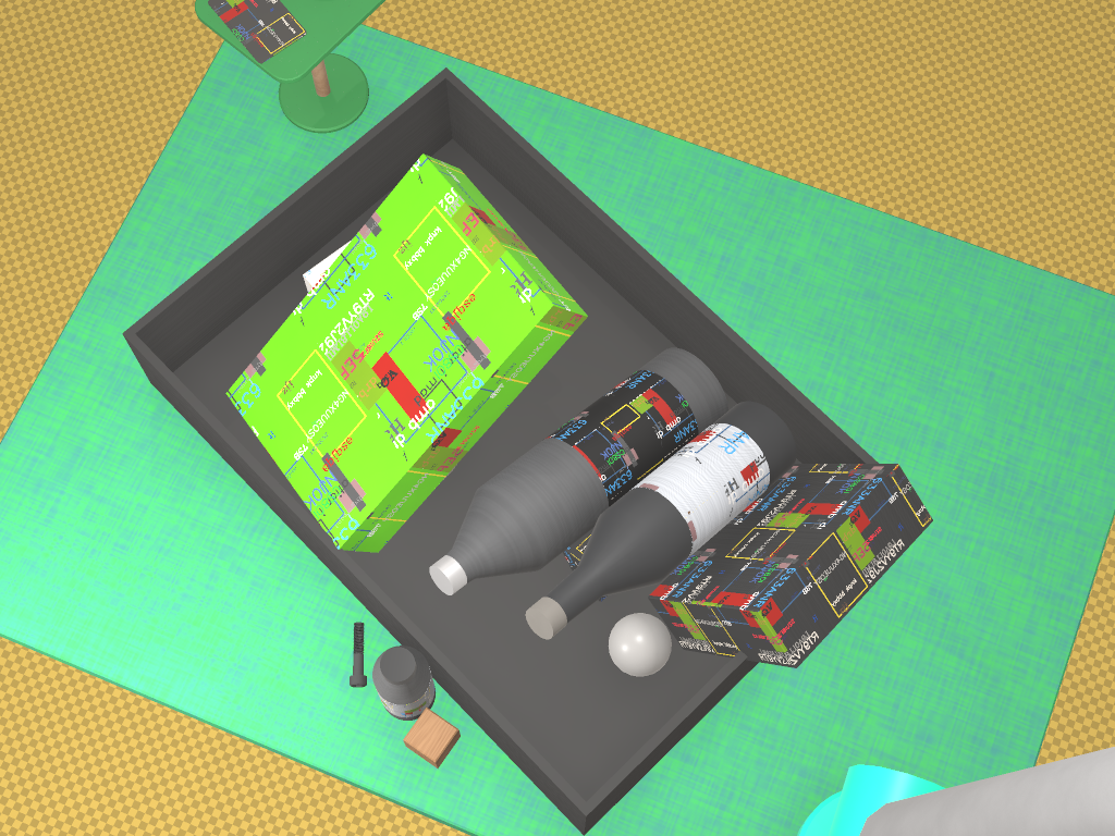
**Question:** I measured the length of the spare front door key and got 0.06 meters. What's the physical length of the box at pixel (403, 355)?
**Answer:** 0.3 meters

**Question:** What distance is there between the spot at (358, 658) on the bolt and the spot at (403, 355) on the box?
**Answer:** 0.29 meters

